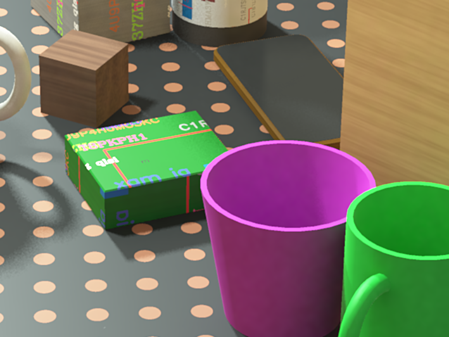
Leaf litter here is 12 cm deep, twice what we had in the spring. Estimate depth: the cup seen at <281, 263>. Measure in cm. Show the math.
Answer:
True size ≈ 7.3 cm
Edge pixels: (207, 220), (344, 257)
Size in pixels = √((344 - 207)² + (257 - 220)²) = 142 px
Focal length ≈ 2090 px
Depth = focal length × true size / size in pixels = 2090 × 7.3 / 142 = 107.4 cm
